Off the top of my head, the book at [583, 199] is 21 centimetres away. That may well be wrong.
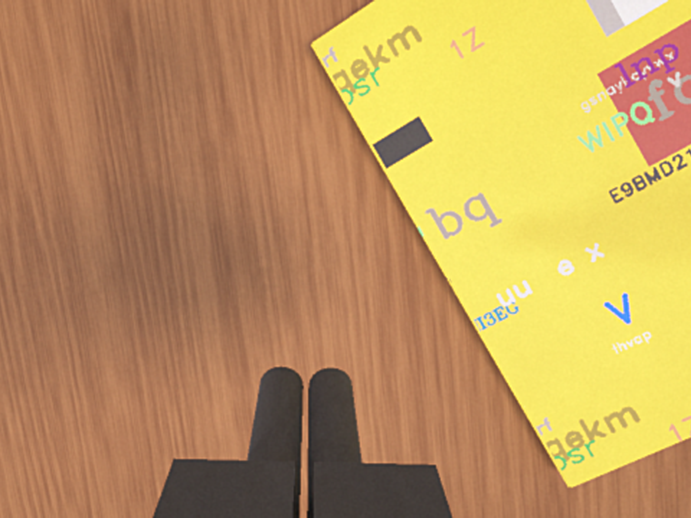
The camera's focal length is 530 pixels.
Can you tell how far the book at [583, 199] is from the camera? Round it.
Around 23 centimetres.

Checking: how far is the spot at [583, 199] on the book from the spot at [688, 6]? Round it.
Around 8 centimetres.

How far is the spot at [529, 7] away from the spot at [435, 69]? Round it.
Around 4 centimetres.

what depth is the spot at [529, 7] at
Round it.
Around 22 centimetres.

